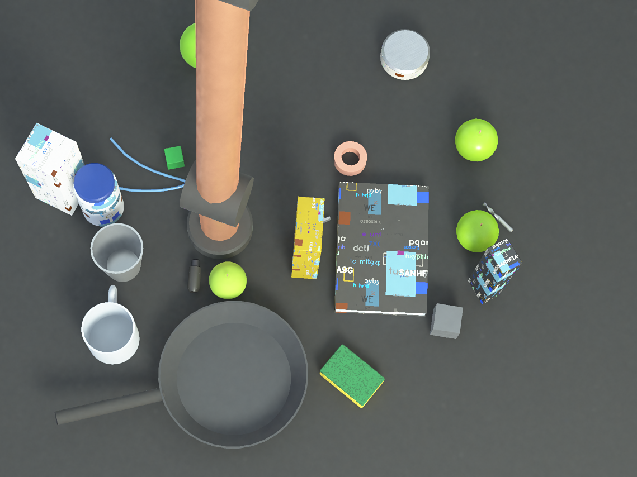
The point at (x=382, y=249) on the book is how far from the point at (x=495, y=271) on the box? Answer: Around 0.23 metres.
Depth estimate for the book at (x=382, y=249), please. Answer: Around 2.2 metres.
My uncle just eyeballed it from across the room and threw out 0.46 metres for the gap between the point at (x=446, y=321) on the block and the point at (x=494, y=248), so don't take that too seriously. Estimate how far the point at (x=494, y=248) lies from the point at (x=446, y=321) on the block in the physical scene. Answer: Around 0.18 metres.
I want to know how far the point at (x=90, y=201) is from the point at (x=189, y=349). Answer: Around 0.29 metres.
